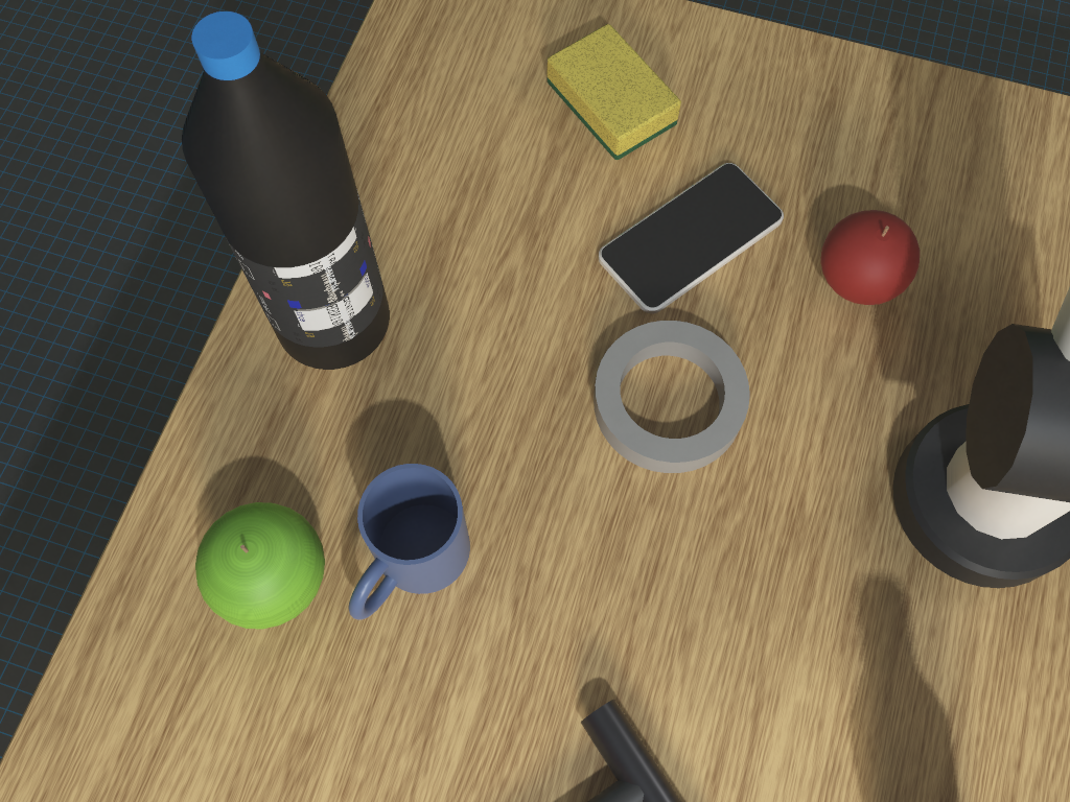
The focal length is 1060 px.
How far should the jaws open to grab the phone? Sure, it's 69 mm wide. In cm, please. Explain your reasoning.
Physical size: about 6.9 cm (as stated)
No estimate is needed, so the answer is 6.9 cm.
